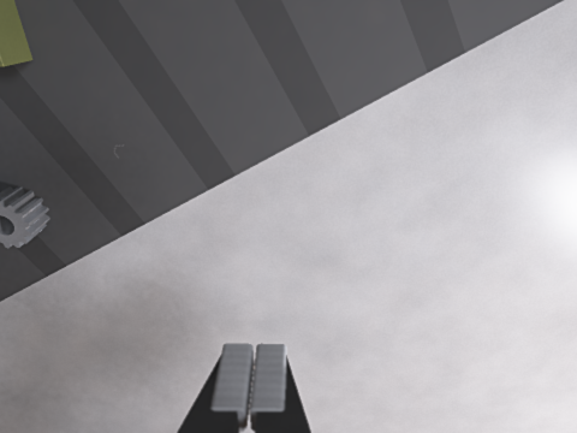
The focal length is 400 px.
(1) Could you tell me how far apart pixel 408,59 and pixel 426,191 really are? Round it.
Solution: Approximately 6 cm.
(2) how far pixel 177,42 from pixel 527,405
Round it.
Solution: Roughly 31 cm.
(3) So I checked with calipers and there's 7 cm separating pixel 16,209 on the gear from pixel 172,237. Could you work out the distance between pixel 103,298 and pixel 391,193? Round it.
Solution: Straight line: 17 cm.
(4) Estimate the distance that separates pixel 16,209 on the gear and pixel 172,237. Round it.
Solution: You said it's 7 cm.
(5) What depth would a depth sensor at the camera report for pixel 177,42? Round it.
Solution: 16 cm from the camera.
